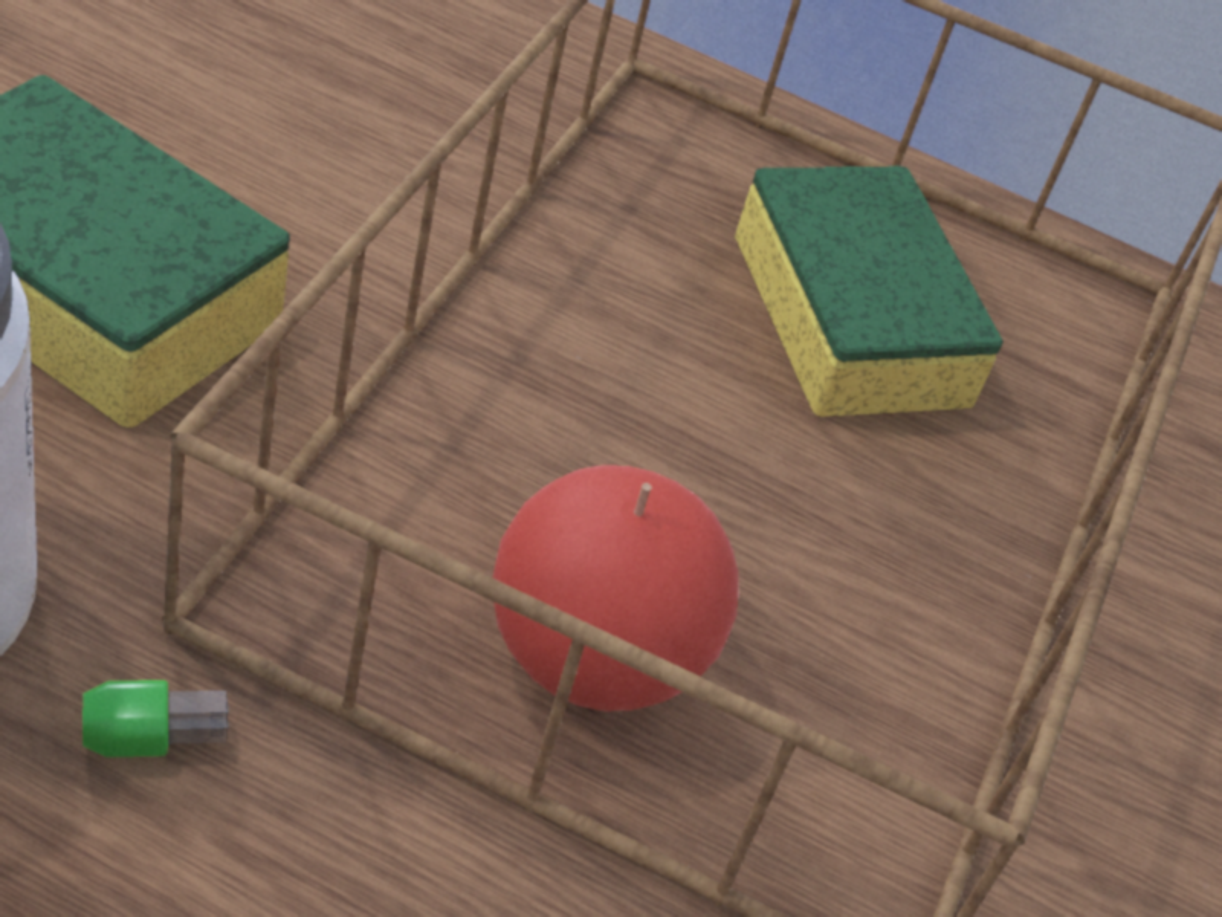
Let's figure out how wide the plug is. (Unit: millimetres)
19
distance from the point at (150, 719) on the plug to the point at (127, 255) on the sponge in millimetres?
150
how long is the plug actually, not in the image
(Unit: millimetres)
35
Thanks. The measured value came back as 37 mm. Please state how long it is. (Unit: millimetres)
37
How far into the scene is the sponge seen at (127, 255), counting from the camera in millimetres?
586
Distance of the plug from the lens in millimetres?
503
